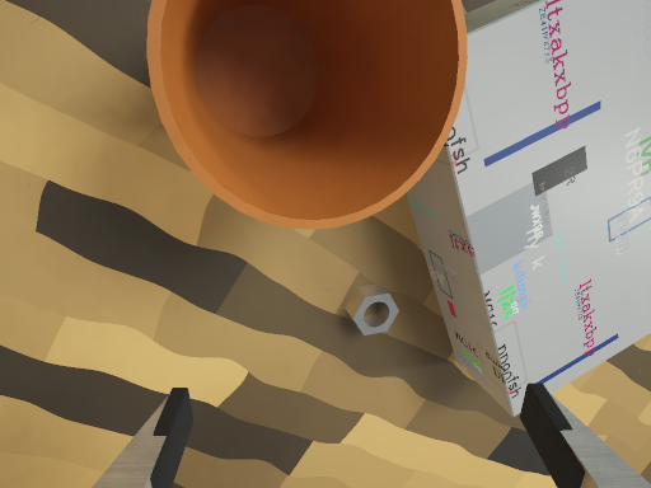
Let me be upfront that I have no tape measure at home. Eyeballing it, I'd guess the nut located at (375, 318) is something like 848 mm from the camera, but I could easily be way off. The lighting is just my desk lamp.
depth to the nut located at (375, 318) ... 268 mm
